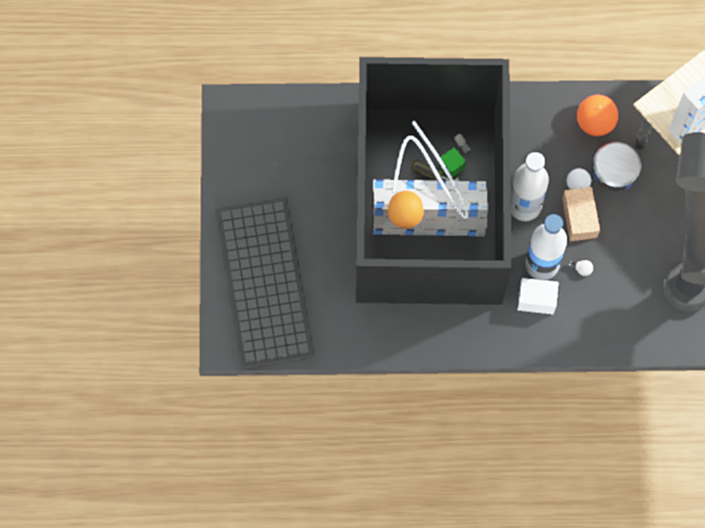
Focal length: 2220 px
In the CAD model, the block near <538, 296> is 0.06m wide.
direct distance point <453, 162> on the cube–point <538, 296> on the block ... 0.28m.
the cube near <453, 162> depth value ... 3.86m.
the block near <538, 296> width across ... 0.06m.
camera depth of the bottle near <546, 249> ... 3.69m.
